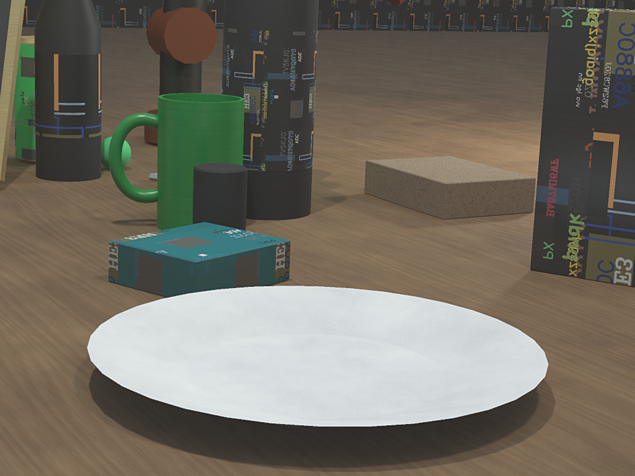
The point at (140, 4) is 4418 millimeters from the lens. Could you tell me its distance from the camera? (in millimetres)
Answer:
4418 millimeters
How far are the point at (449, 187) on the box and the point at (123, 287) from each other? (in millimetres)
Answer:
409 millimeters
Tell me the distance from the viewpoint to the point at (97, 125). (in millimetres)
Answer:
1341 millimeters
